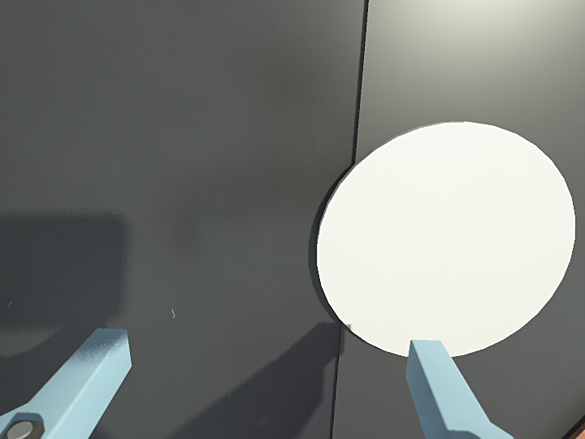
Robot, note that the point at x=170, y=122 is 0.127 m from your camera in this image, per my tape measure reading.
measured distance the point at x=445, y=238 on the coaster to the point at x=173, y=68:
0.102 m
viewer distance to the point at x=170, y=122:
0.127 m
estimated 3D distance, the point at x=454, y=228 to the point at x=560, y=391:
0.087 m
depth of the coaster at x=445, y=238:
0.134 m
